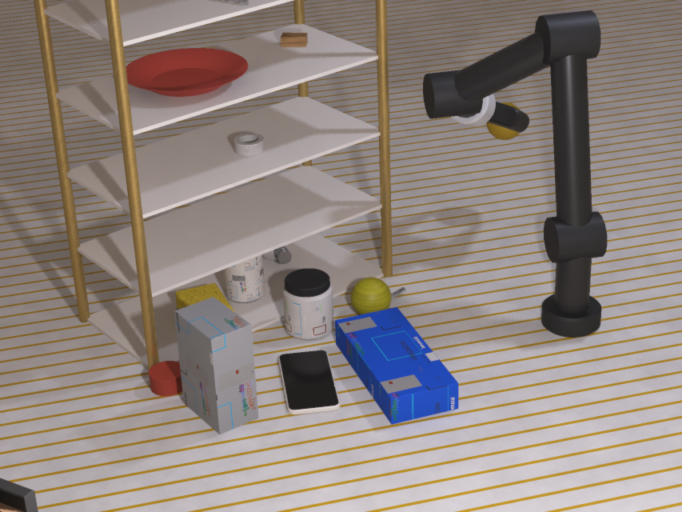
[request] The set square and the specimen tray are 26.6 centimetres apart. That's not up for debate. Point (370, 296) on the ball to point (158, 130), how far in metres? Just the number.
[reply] 0.97
